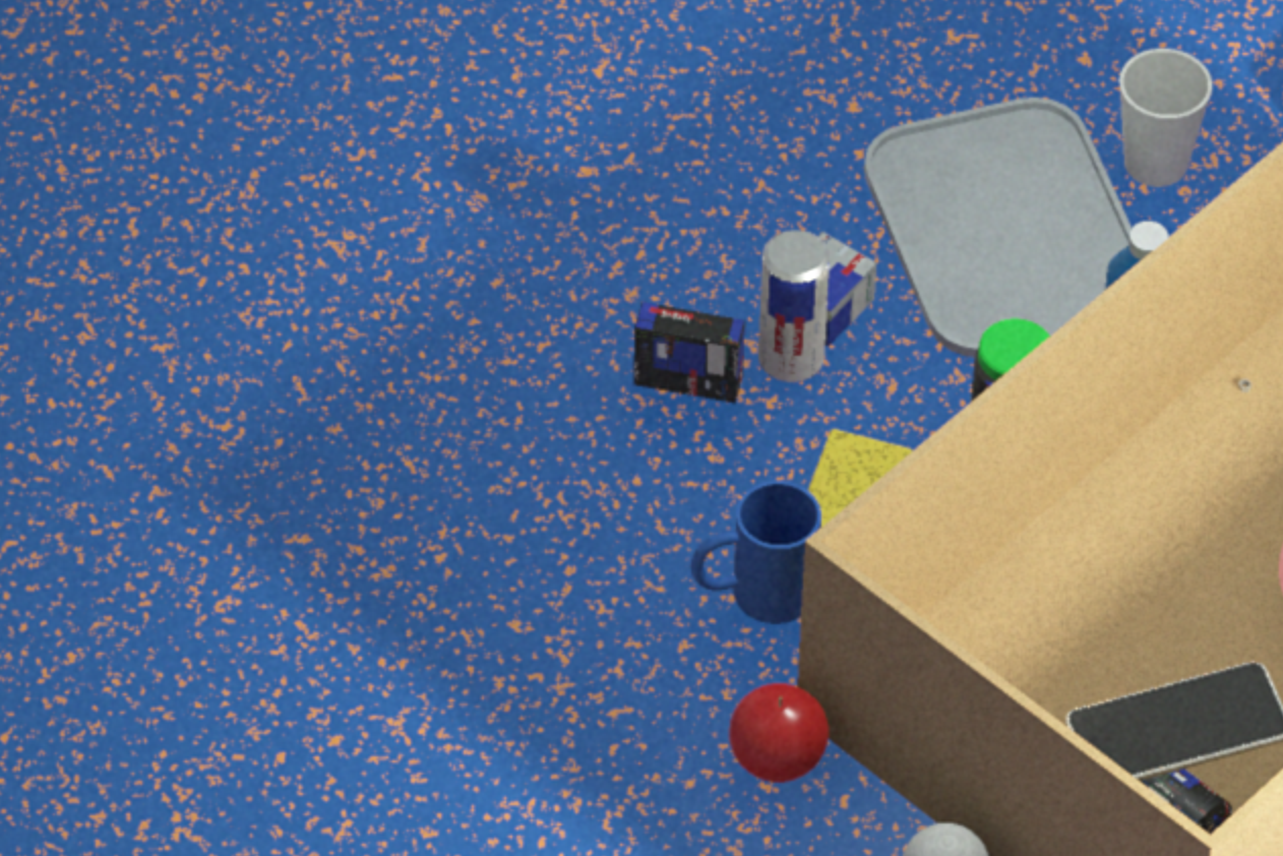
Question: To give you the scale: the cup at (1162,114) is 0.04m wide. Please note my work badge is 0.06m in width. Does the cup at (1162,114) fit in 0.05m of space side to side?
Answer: Yes.

